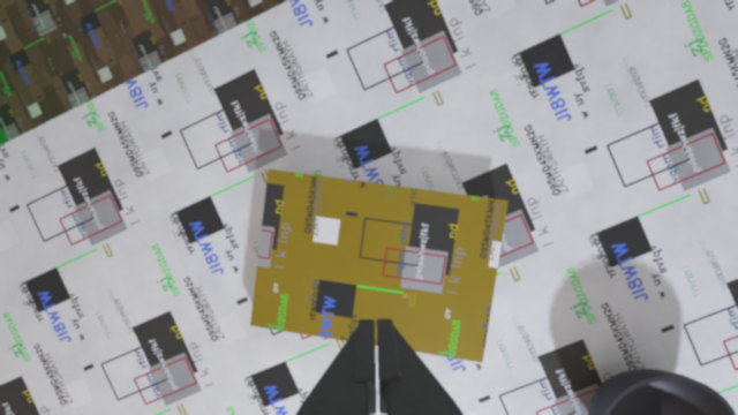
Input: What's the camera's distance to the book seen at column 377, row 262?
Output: 22 cm.
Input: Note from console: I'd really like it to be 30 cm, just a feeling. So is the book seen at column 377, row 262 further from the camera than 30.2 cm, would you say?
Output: No.
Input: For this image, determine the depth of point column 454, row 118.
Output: 22.8 cm.
